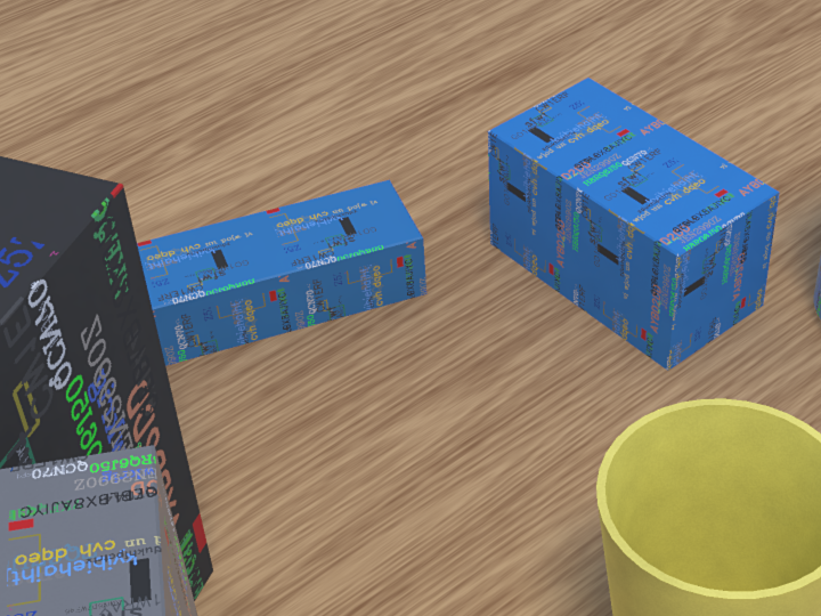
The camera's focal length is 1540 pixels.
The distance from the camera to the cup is 596 mm.
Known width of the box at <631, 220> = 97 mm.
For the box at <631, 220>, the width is 97 mm.
